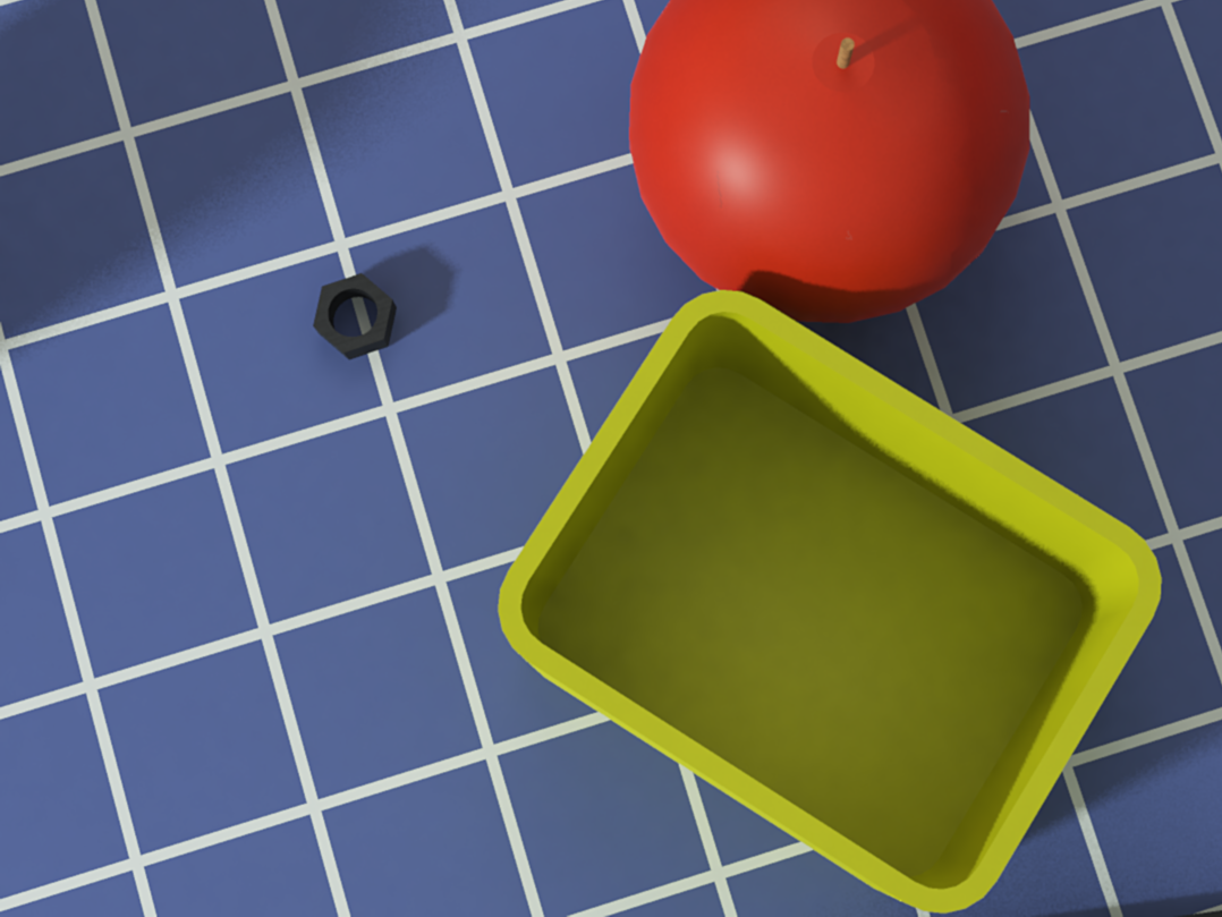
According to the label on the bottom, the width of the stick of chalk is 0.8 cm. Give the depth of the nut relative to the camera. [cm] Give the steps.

Real span ≈ 2.0 cm
Endpoints: (322, 287), (388, 345)
Span in the image = √((388 − 322)² + (345 − 287)²) = 88 px
Focal length ≈ 2150 px
Depth = focal length × real span / span in the image = 2150 × 2.0 / 88 = 48.9 cm
